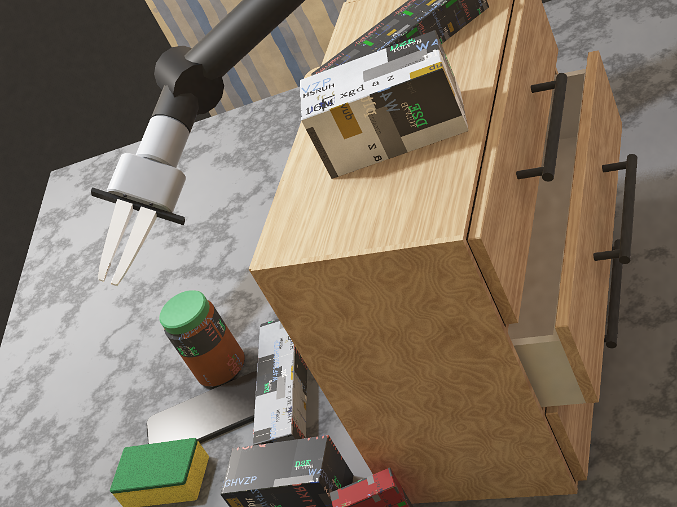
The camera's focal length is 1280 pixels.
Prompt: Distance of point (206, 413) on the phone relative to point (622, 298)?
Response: 51.4 cm

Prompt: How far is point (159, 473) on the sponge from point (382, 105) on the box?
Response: 56.3 cm

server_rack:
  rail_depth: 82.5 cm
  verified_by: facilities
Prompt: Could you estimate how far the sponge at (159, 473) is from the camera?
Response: 147 cm

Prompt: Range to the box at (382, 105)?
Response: 114 cm

